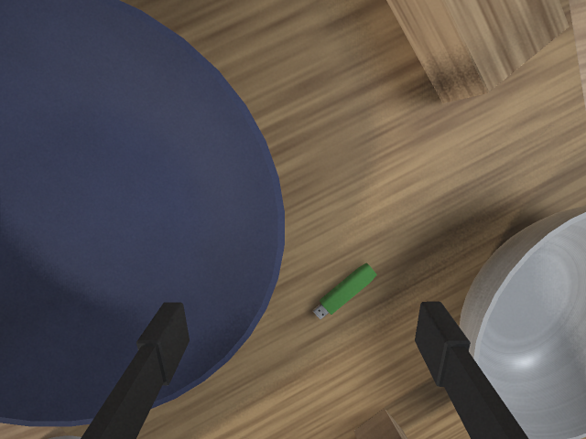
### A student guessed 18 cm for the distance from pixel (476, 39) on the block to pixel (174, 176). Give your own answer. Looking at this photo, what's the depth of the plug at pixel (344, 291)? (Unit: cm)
17.5

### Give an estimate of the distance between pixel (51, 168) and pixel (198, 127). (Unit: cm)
7

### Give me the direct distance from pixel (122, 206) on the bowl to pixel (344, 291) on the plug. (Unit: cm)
12.7

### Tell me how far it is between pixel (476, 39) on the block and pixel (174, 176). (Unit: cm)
14.9

